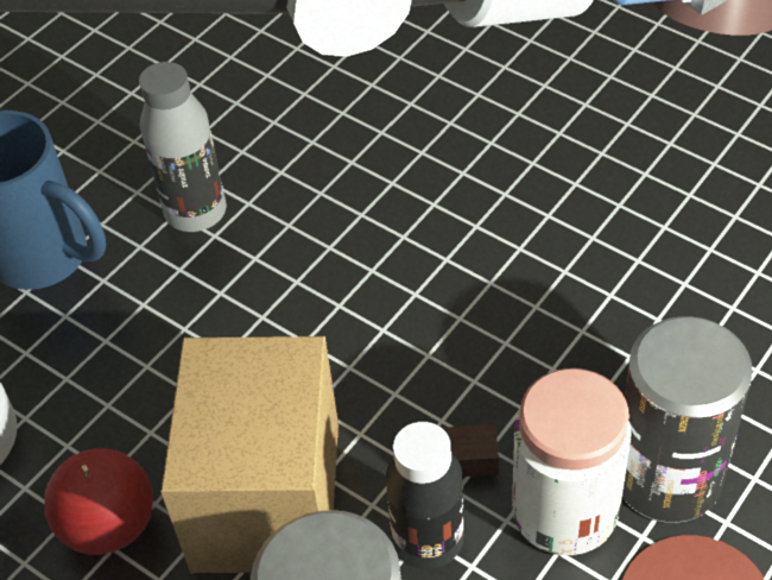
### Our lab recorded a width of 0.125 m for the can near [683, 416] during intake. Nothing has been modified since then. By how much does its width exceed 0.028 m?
0.097 m

